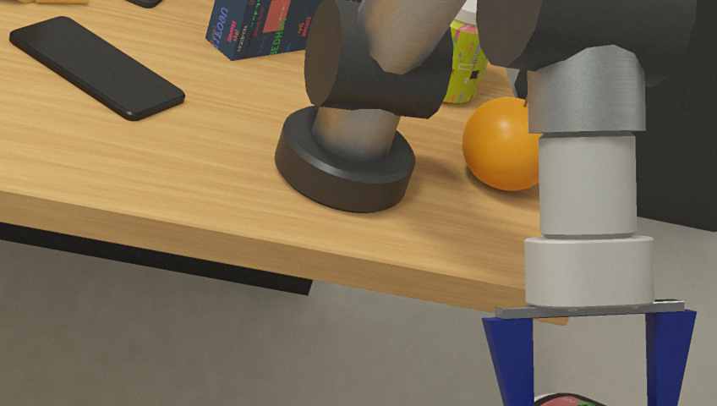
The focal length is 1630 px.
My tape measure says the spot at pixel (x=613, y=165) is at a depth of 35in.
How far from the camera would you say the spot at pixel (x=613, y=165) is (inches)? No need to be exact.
35in

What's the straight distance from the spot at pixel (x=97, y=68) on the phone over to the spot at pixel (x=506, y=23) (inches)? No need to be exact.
22in

